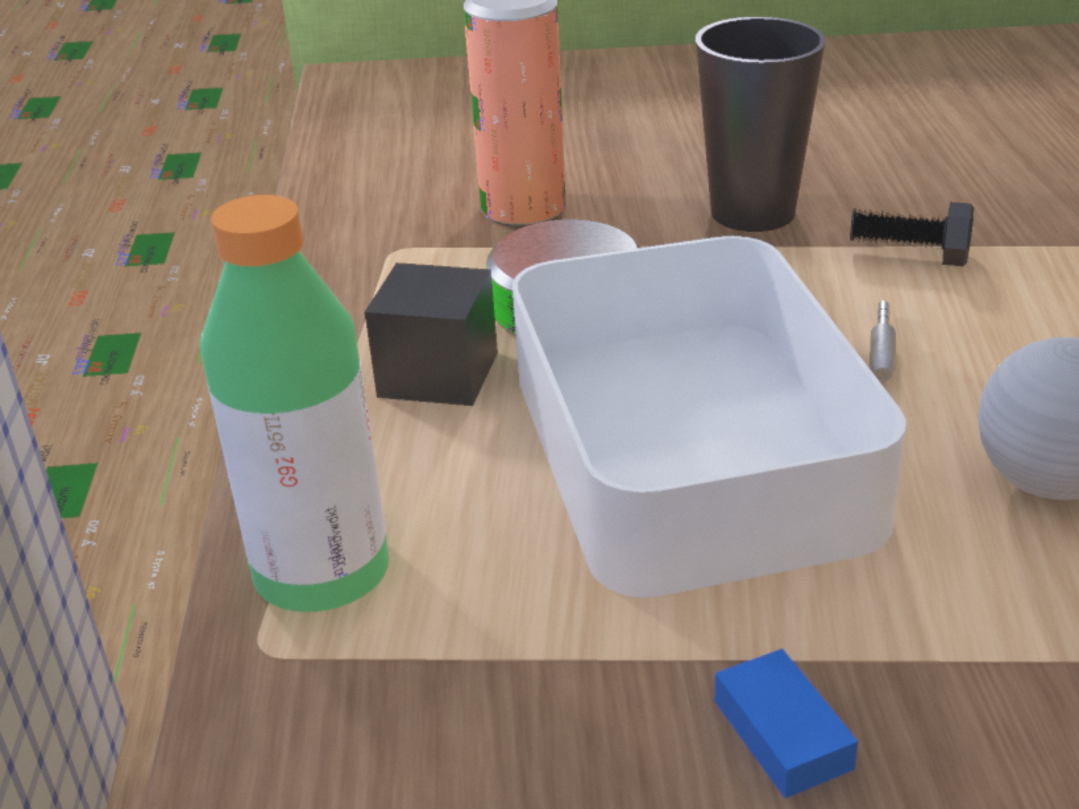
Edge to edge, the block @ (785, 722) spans 3.2 centimeters.
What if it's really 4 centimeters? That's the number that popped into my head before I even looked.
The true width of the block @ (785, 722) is 3.2 centimeters.
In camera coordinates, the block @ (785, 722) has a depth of 48.9 centimeters.
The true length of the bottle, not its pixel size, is 17 centimeters.
